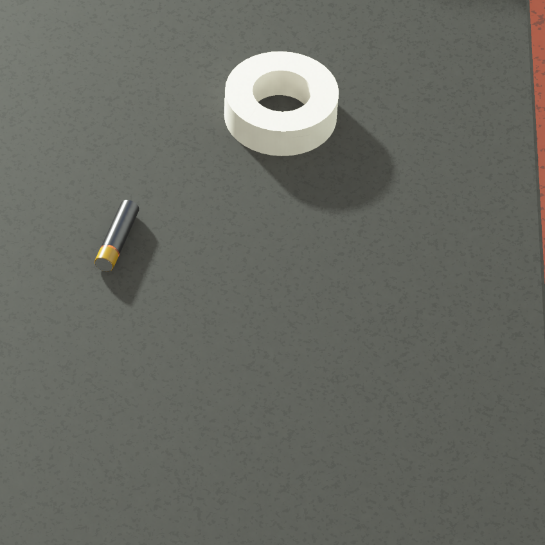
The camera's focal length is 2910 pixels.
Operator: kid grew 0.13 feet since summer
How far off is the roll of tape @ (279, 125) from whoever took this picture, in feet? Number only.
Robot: 5.1
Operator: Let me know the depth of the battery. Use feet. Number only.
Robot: 5
